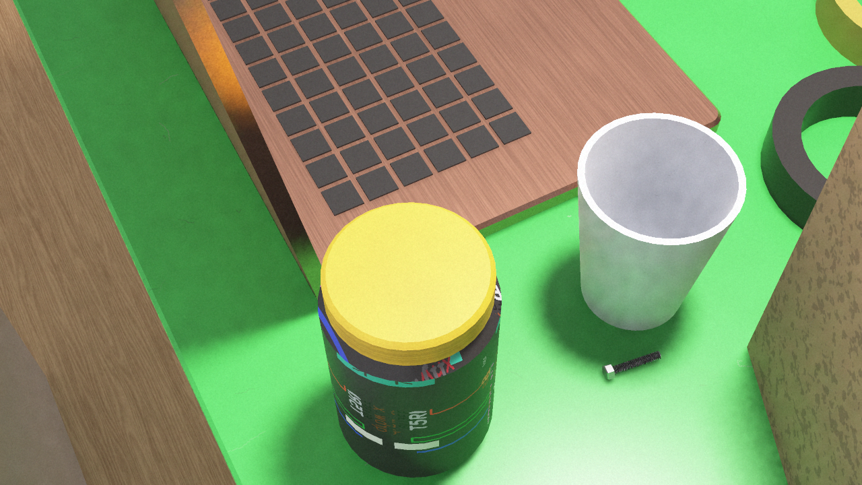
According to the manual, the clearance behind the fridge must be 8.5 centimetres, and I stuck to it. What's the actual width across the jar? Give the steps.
Distance ≈ 39.0 cm
Edge pixels: (327, 355), (499, 323)
Span in pixels = √((499 − 327)² + (355 − 323)²) = 175 px
Focal length ≈ 1070 px
Physical span = distance × span in pixels ÷ focal length = 39.0 × 175 ÷ 1070 = 6.4 cm
